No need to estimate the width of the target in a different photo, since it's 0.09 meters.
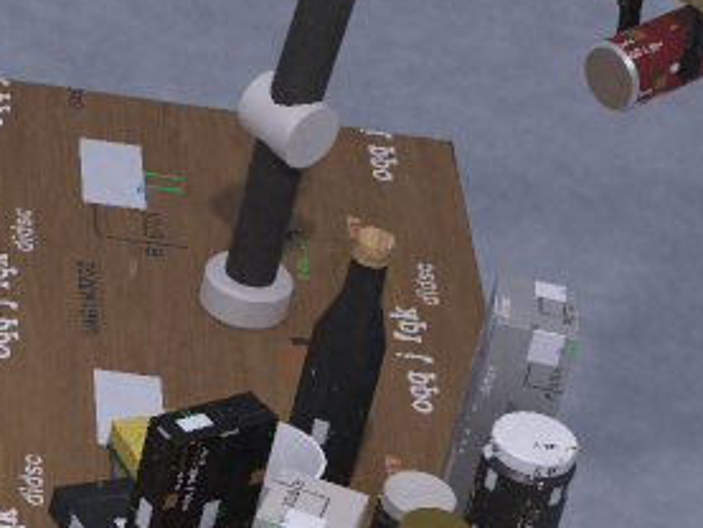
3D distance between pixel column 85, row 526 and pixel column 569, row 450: 0.38 meters
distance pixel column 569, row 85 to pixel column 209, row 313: 2.34 meters
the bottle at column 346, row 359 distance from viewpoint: 3.2 meters
